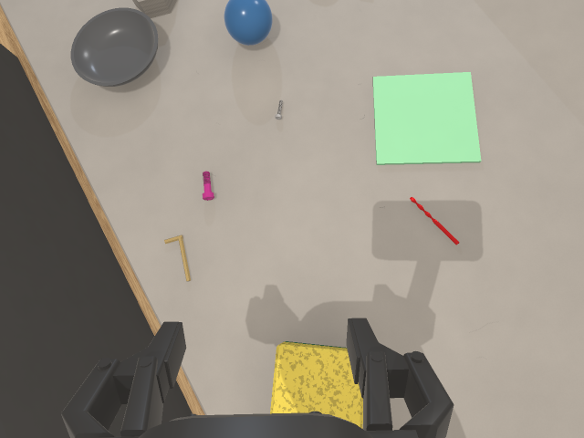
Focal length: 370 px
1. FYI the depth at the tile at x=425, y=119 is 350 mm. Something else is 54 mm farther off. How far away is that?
404 mm
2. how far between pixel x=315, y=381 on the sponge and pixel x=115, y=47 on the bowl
396 mm
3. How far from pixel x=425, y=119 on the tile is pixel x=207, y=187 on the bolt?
215 mm
